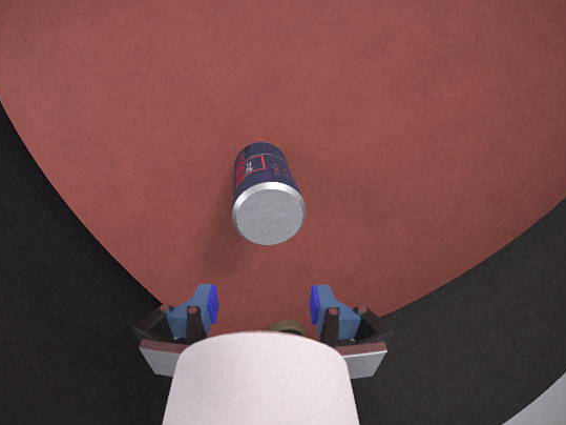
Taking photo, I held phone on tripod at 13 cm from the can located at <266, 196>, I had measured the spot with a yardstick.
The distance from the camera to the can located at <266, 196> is 13 cm.
